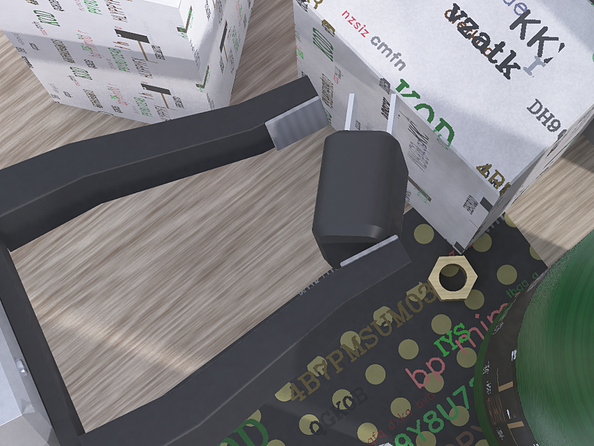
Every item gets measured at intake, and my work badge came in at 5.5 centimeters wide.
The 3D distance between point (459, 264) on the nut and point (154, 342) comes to 12 centimeters.
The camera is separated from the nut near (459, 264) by 70 centimeters.
